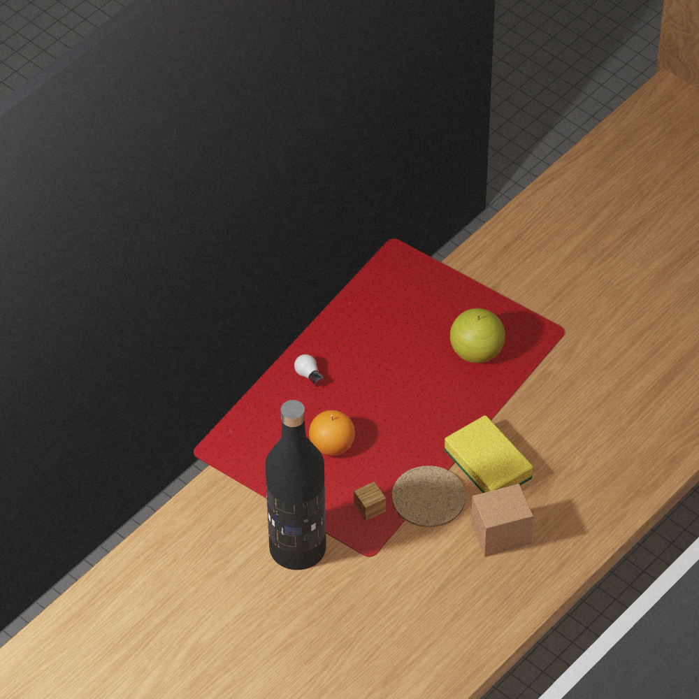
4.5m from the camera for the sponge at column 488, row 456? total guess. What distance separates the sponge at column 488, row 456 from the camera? 3.91m
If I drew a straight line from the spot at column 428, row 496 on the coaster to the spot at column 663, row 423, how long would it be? 0.35m
